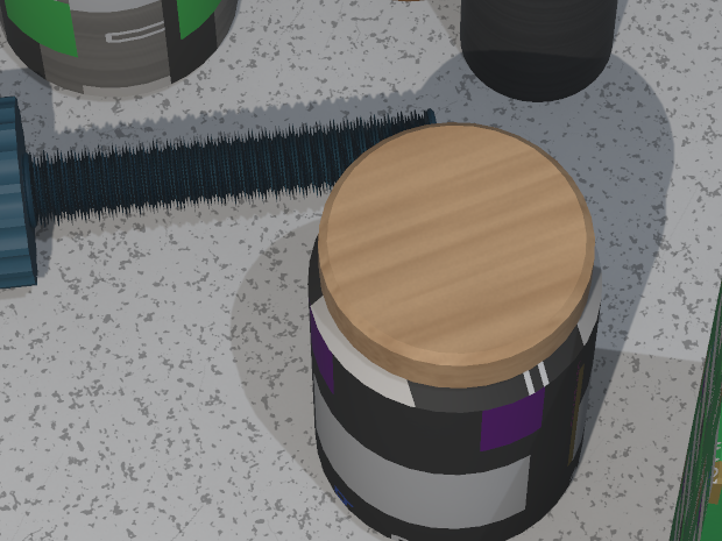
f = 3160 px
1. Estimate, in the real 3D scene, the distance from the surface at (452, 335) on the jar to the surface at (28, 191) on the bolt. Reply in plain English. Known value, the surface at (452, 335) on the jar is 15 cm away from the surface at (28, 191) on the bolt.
It comes to 15 cm.
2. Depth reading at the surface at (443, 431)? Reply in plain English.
That's 71.6 cm.
